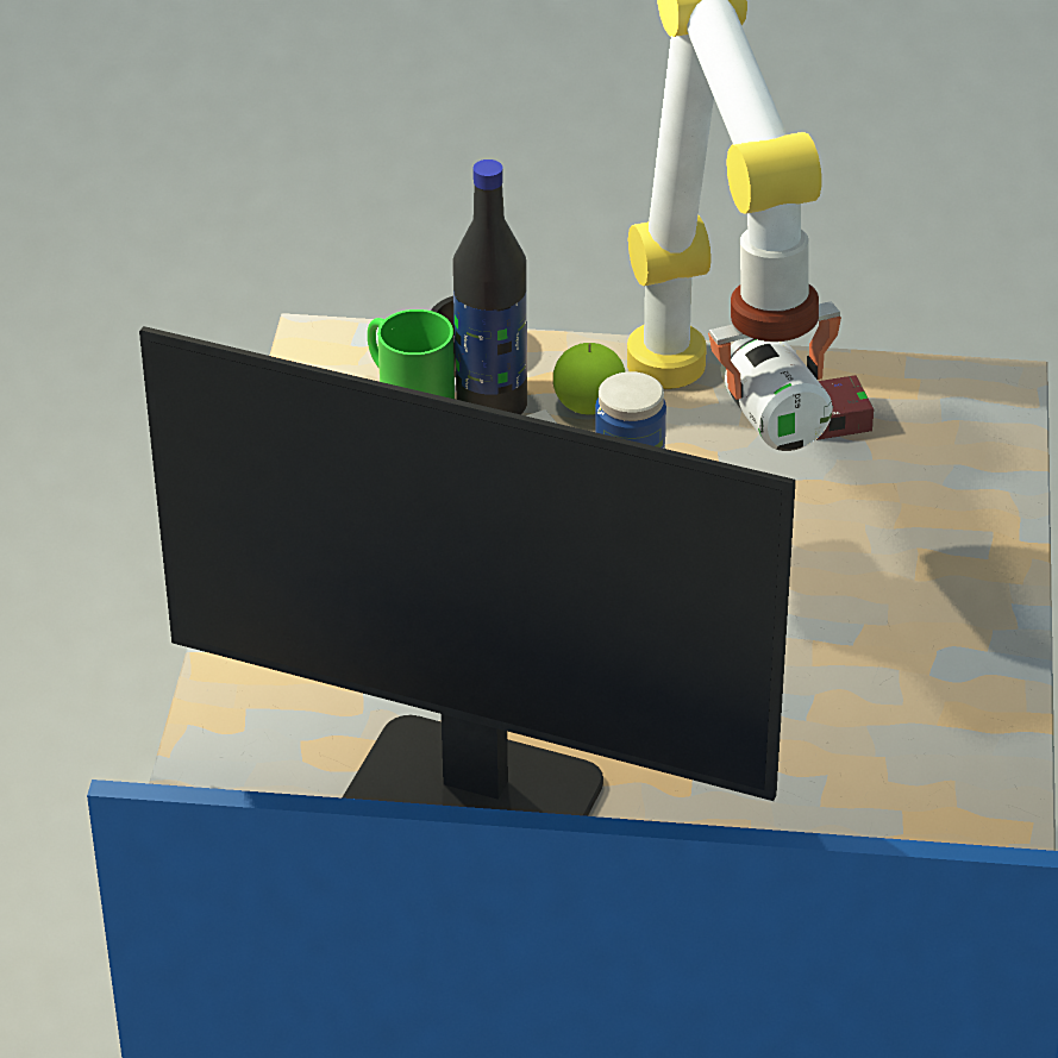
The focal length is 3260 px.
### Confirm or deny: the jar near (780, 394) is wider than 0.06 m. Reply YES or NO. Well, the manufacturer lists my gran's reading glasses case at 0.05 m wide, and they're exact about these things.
YES

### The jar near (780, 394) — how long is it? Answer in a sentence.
Along its longest axis, the jar near (780, 394) measures 0.13 m.

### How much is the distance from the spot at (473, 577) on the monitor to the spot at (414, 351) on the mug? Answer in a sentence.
The distance from the spot at (473, 577) on the monitor to the spot at (414, 351) on the mug is 0.69 m.

